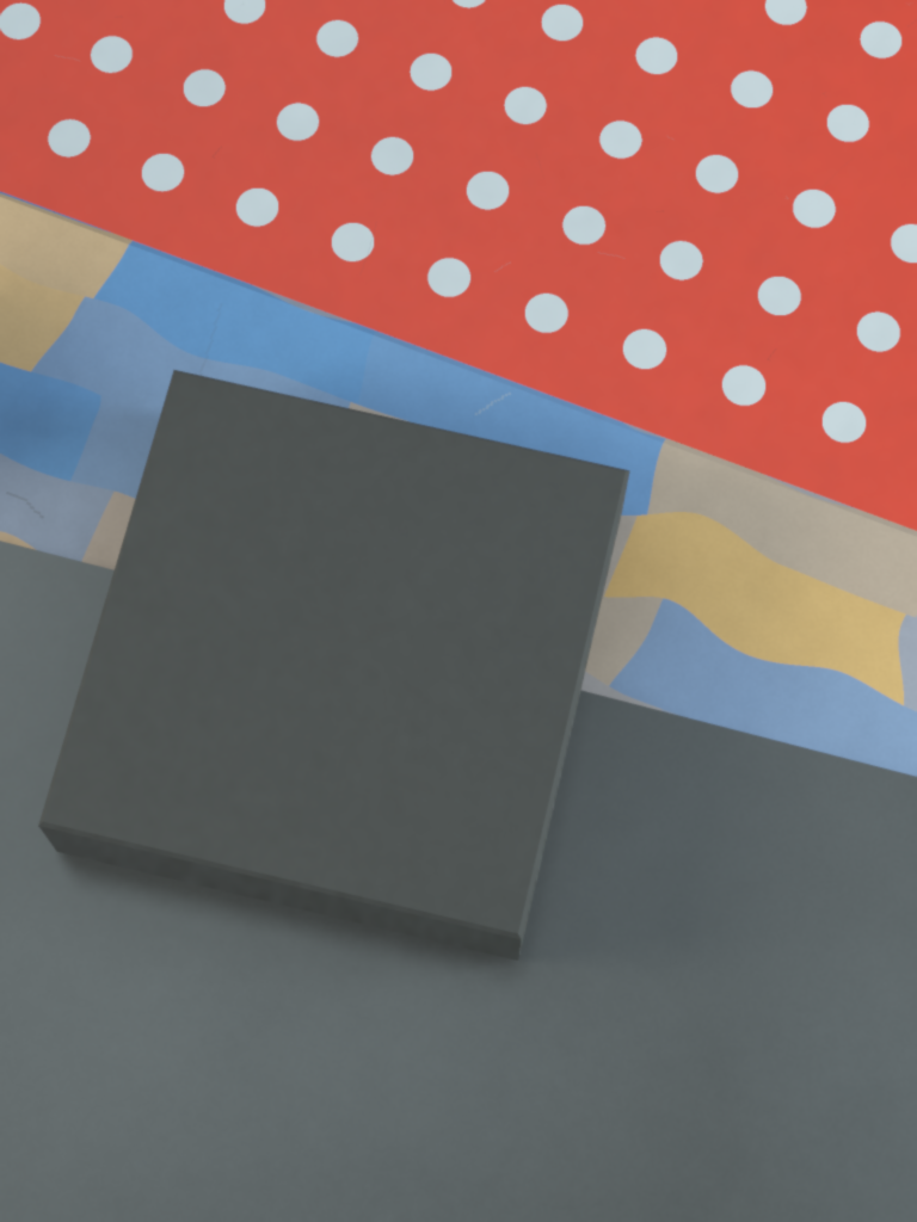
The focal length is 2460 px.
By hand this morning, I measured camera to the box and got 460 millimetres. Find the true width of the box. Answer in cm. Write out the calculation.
Depth ≈ 46.0 cm (given)
Opposite edges: (104, 606), (575, 715)
Span in pixels = √((575 - 104)² + (715 - 606)²) = 483 px
True span = depth · span in pixels / focal length = 46.0 · 483 / 2460 = 9.0 cm
